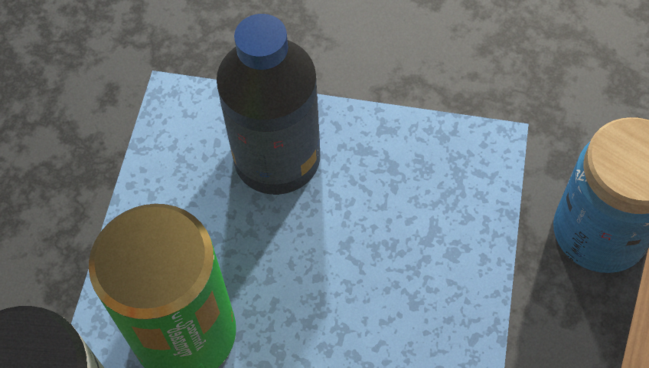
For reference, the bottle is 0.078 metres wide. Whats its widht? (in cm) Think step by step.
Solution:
True size = 7.8 cm (from the question)
So the width is 7.8 cm.
